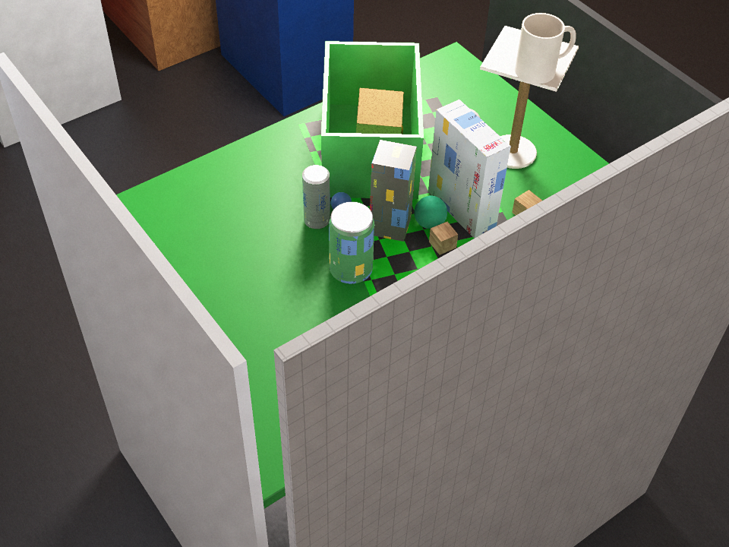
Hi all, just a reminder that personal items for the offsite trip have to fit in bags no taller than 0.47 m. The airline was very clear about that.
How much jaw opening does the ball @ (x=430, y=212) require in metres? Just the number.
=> 0.06
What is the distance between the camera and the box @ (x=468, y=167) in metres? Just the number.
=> 1.91
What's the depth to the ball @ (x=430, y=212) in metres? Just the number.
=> 1.97
